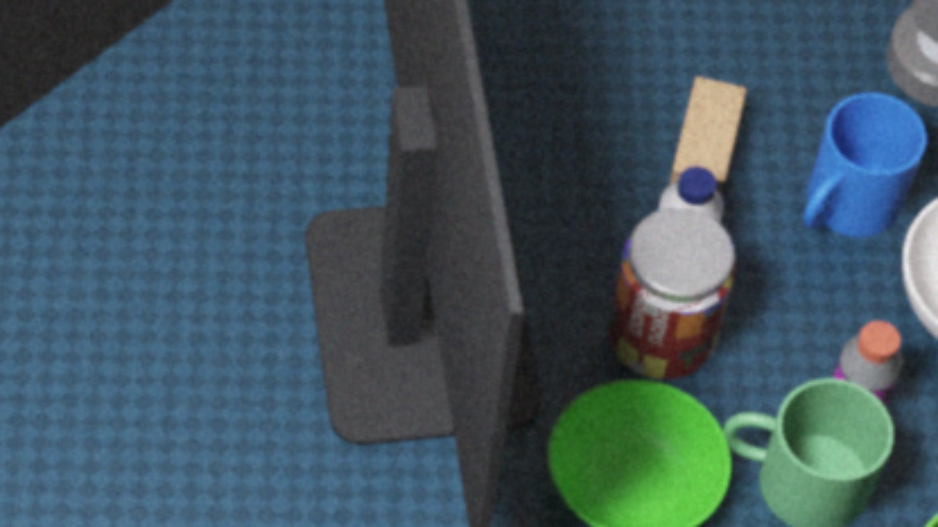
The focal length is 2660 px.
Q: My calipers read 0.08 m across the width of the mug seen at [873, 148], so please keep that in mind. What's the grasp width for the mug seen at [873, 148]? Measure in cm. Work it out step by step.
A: Real span ≈ 8.0 cm, as given
No estimate is needed, so the answer is 8.0 cm.
